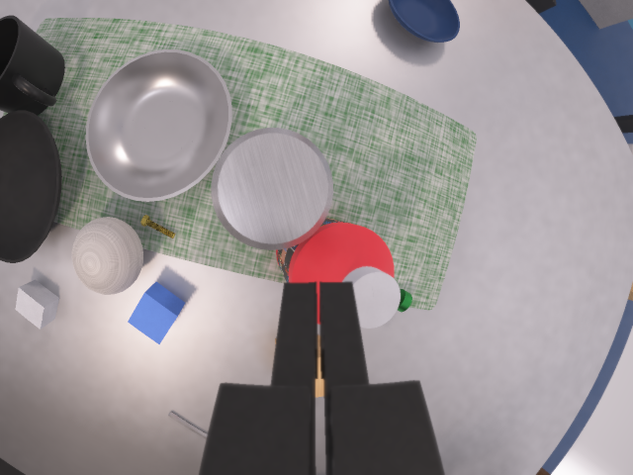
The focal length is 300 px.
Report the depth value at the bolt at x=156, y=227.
0.241 metres
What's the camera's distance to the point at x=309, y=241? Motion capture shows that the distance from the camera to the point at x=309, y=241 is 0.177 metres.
0.177 metres
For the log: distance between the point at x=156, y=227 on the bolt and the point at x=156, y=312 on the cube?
0.076 metres
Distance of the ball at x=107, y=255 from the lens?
0.183 metres
